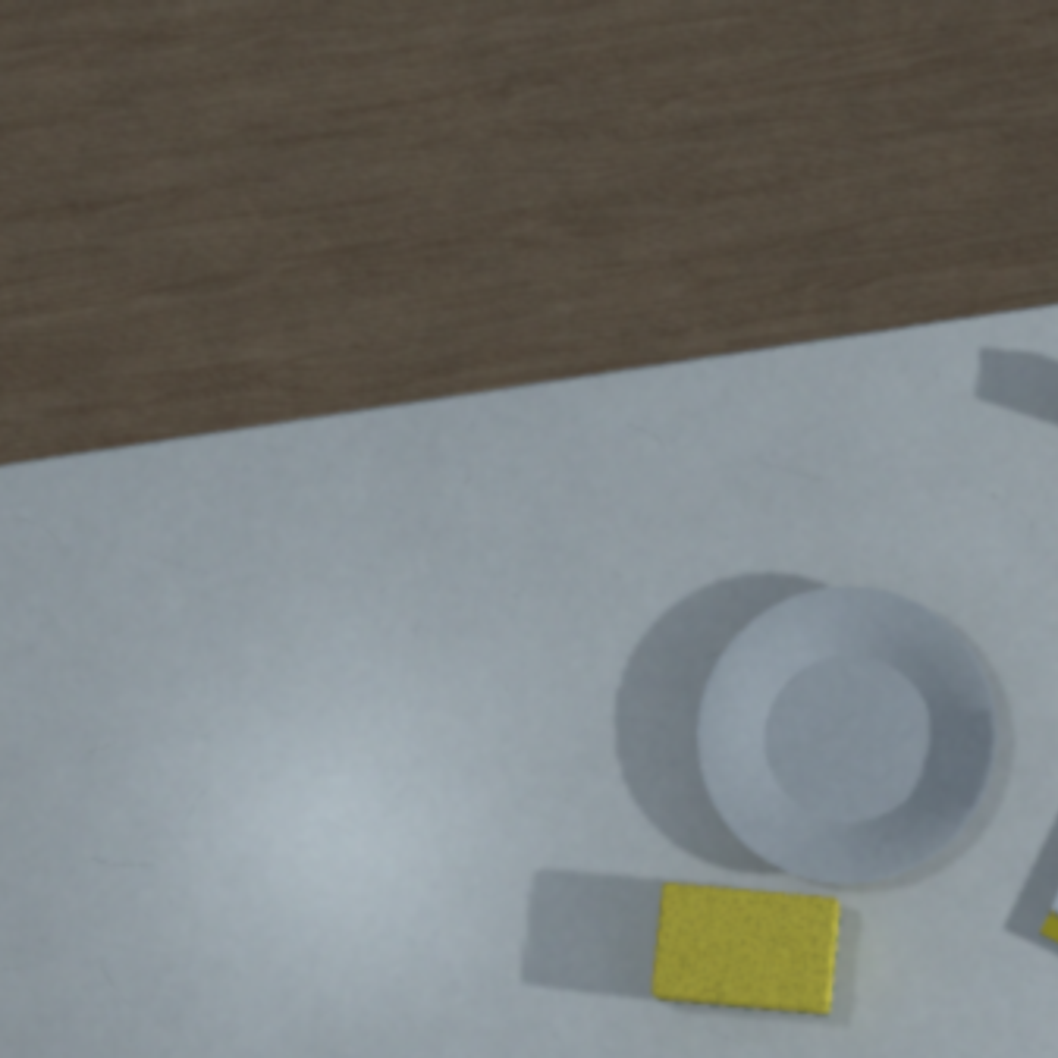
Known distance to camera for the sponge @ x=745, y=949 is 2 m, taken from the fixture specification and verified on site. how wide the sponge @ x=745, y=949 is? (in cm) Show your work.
Distance from the camera ≈ 200.0 cm (your figure)
Edge pixels: (740, 1004), (751, 889)
Apparent size = √((751 − 740)² + (1004 − 889)²) = 116 px
Focal length ≈ 3260 px
Actual size = distance from the camera × apparent size ÷ focal length = 200.0 × 116 ÷ 3260 = 7.1 cm
